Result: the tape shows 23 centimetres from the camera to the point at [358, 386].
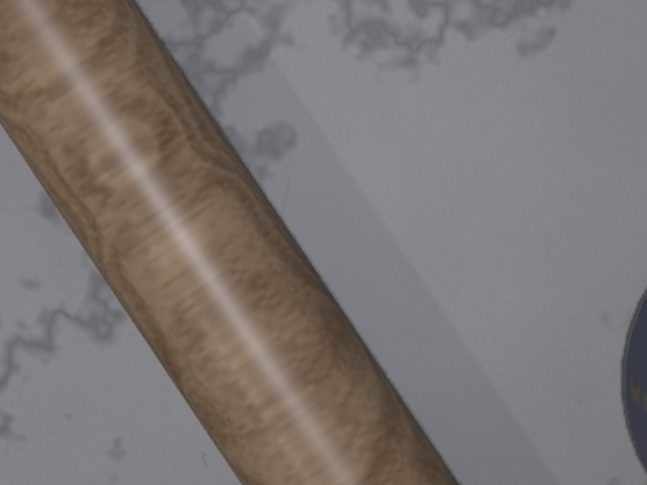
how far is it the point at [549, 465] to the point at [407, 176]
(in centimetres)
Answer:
about 5 centimetres
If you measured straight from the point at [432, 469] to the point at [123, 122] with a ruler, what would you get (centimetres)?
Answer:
about 6 centimetres
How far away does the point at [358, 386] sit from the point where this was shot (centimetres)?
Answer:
23 centimetres
